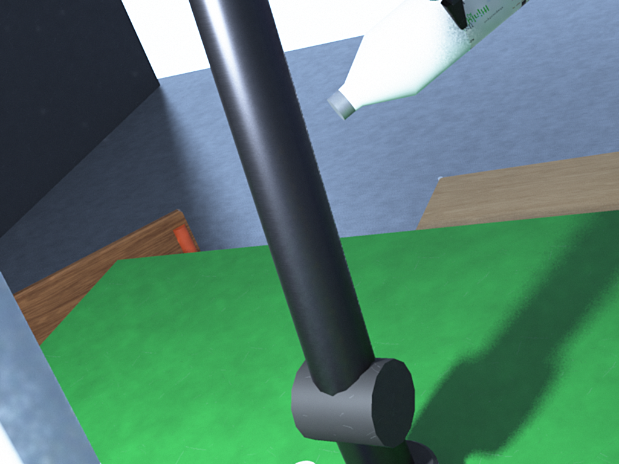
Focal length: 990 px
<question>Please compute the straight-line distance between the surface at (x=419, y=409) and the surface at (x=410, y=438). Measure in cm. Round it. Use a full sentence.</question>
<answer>Measured in 3D, the distance from the surface at (x=419, y=409) to the surface at (x=410, y=438) is 4 cm.</answer>
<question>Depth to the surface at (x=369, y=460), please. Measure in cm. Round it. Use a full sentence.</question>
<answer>The surface at (x=369, y=460) has a depth from the camera of 91 cm.</answer>
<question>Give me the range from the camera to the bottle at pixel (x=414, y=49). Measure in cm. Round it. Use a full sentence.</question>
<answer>The bottle at pixel (x=414, y=49) sits 105 cm from the camera.</answer>
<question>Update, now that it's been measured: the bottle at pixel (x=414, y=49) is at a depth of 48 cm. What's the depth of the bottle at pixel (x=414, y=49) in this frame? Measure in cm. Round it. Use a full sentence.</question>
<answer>The camera is separated from the bottle at pixel (x=414, y=49) by 48 cm.</answer>
